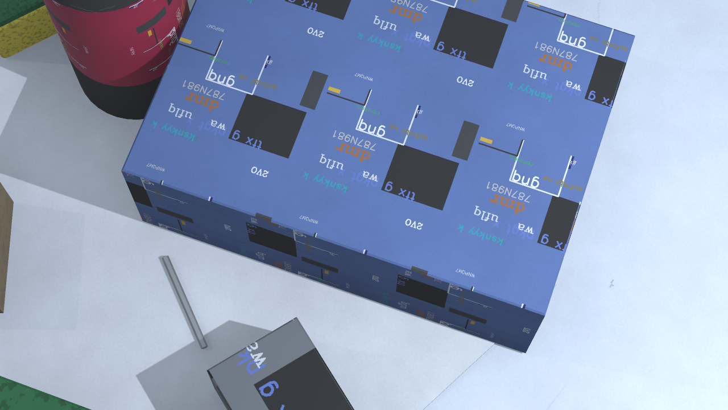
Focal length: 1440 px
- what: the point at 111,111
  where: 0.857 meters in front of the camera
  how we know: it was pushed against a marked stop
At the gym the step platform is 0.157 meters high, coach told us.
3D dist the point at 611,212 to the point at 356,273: 0.165 meters
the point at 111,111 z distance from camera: 0.857 meters
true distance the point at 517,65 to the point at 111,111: 0.246 meters
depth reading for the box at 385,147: 0.765 meters
